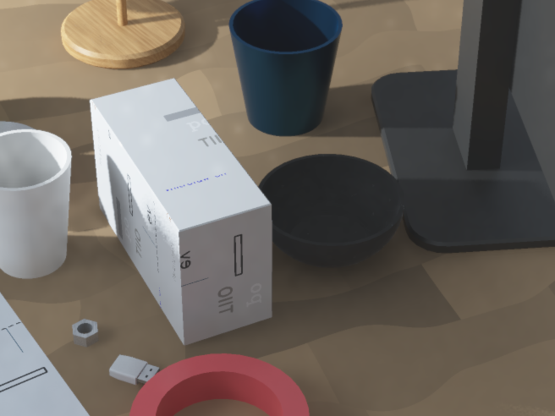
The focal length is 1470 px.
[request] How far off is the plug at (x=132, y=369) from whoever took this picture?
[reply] 36.7 inches
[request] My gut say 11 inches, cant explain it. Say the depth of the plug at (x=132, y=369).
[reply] 36.7 inches
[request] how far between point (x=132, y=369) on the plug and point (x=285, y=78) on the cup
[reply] 10.9 inches
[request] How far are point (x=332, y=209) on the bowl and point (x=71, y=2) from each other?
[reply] 14.8 inches
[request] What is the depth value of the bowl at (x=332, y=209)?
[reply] 41.7 inches
